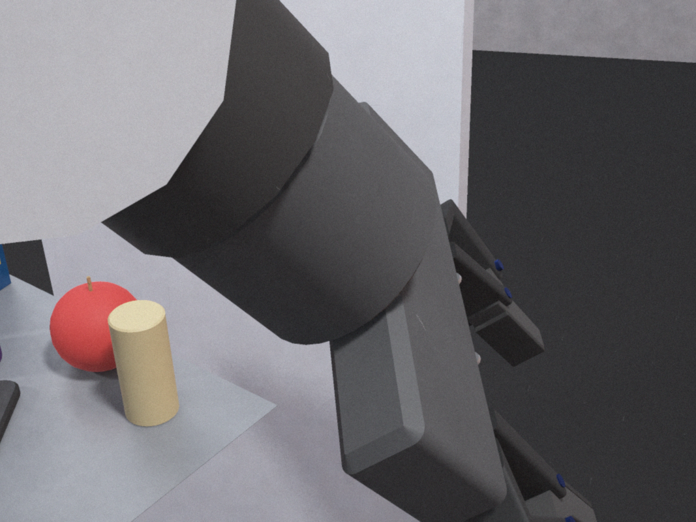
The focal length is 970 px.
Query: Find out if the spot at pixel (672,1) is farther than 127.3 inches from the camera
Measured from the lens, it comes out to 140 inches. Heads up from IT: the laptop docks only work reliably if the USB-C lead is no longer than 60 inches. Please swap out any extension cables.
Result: yes
